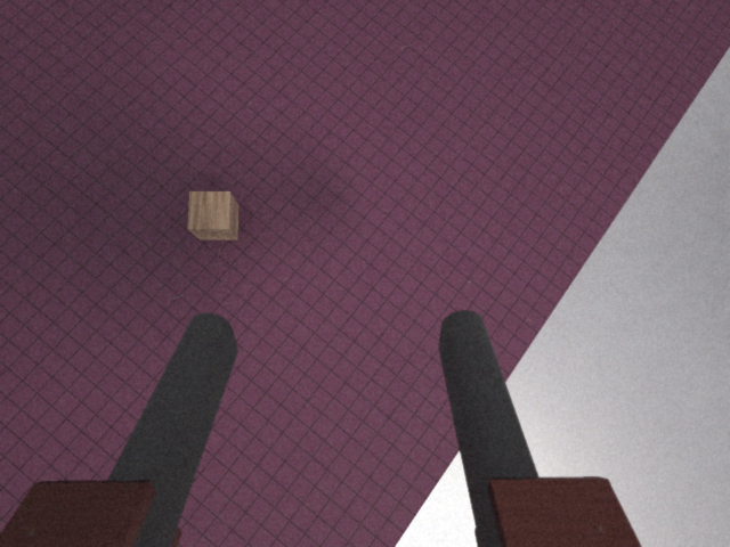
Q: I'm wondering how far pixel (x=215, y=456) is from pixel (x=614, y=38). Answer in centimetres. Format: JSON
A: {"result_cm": 34.1}
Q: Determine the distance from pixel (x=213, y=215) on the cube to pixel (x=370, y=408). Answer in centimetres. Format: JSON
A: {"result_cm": 12.3}
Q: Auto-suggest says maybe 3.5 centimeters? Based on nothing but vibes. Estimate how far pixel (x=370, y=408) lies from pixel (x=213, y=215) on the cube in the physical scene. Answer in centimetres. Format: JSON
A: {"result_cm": 12.3}
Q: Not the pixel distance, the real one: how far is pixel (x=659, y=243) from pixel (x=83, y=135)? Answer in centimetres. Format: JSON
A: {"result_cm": 126.5}
